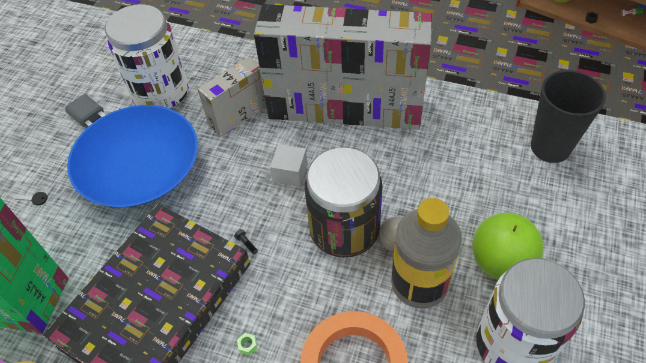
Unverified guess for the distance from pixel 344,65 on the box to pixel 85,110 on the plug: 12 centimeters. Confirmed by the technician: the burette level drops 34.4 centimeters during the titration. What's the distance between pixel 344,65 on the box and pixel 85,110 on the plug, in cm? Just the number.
38
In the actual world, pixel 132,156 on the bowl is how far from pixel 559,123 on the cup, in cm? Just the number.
55.4
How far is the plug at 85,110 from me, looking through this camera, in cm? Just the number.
86.7
